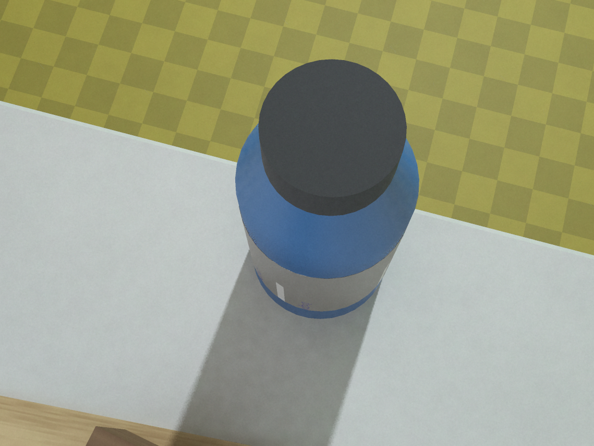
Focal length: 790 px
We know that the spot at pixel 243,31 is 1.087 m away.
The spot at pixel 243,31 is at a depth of 1.087 m.
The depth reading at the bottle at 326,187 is 0.156 m.
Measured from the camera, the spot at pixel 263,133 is 0.159 m away.
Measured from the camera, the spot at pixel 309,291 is 0.212 m away.
